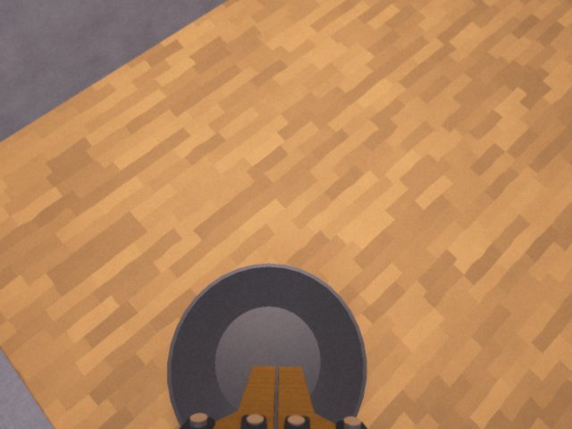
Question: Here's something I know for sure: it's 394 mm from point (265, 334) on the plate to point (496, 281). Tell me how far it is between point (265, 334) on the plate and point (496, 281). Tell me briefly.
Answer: Straight line: 394 mm.

